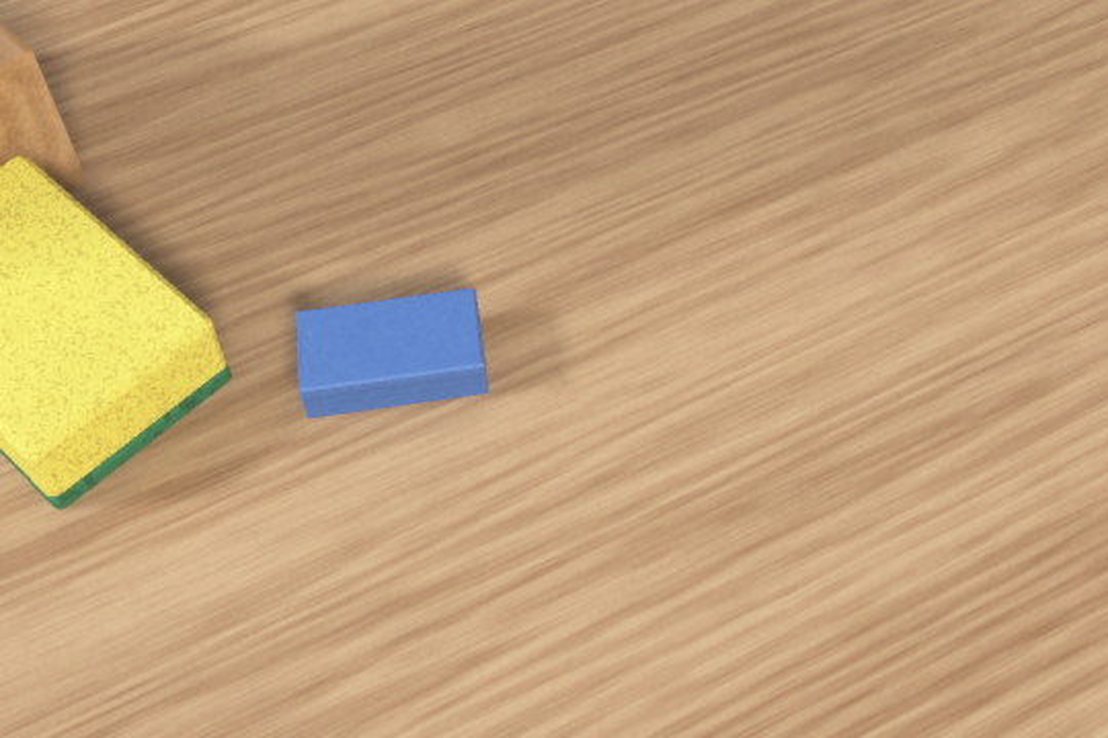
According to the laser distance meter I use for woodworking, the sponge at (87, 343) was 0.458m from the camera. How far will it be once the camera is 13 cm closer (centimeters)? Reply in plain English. That comes to 32.8 cm.
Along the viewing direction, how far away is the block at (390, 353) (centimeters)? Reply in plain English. The camera is 47.2 cm from the block at (390, 353).
